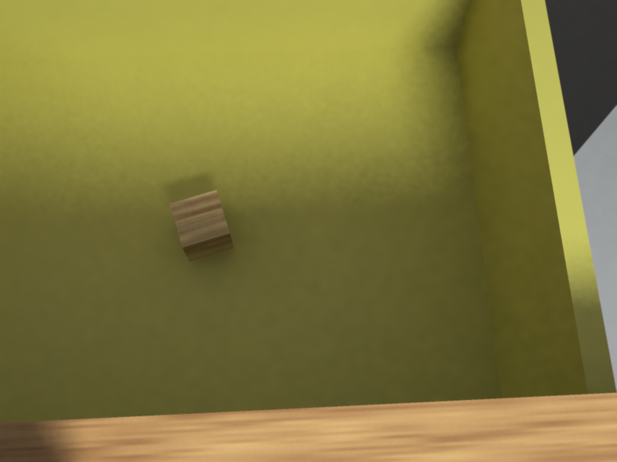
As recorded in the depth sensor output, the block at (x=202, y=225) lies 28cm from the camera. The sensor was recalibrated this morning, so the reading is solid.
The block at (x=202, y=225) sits 28cm from the camera.
